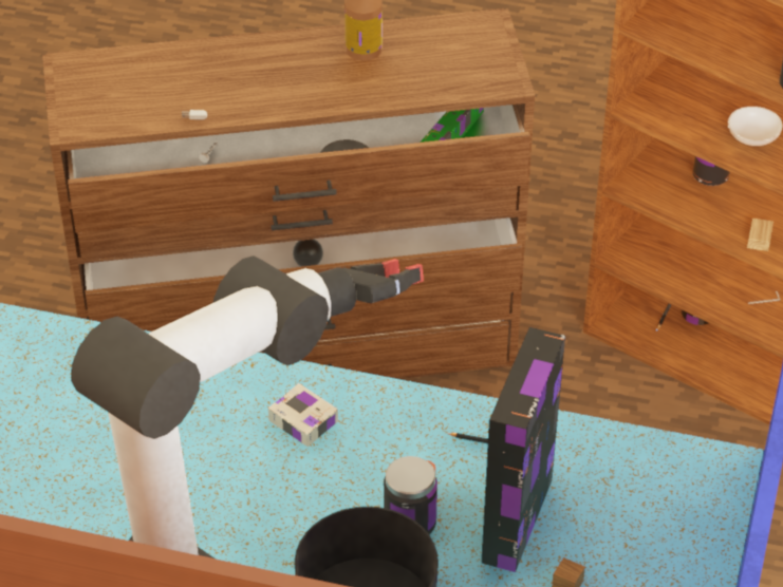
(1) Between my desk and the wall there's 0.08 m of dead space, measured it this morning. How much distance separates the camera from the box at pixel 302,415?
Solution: Roughly 3.2 m
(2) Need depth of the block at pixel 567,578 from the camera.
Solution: Roughly 3 m
